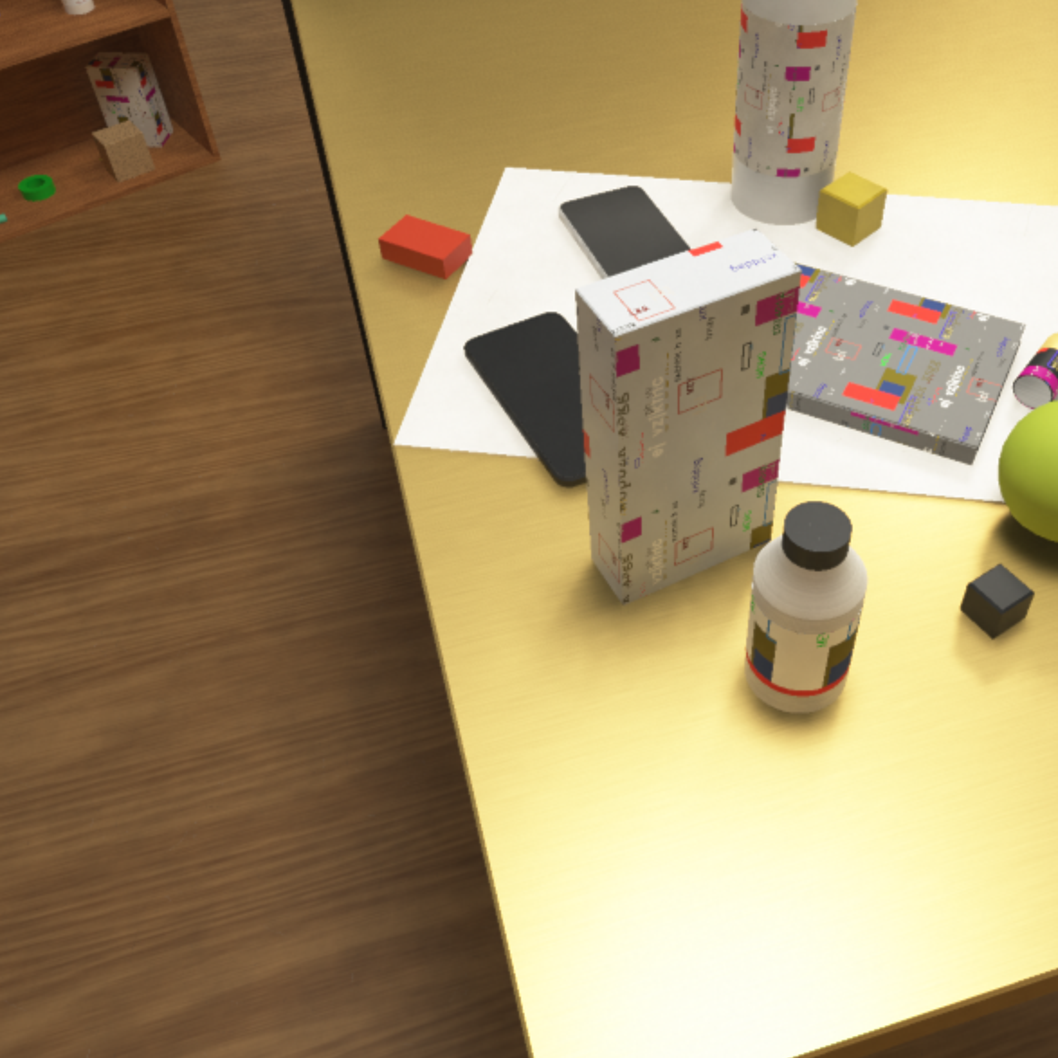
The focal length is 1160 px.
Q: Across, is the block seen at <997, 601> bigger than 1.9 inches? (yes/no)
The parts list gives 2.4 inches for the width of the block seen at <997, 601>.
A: Yes
